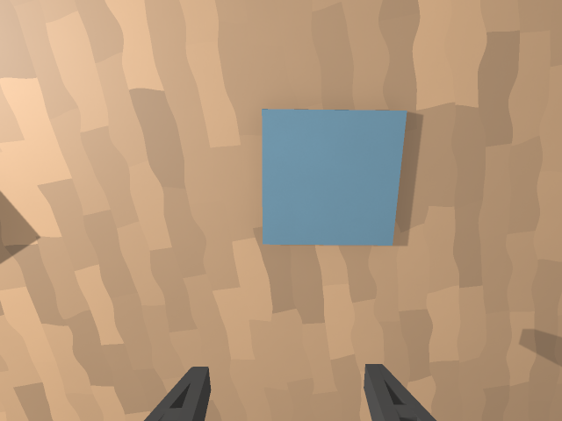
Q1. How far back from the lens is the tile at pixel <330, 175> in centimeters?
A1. 17.7 centimetres

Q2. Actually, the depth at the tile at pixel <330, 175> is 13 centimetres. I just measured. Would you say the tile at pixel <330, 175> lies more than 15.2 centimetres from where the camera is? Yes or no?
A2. no

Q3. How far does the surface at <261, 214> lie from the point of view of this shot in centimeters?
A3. 14 centimetres

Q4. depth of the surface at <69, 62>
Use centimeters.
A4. 12.4 centimetres

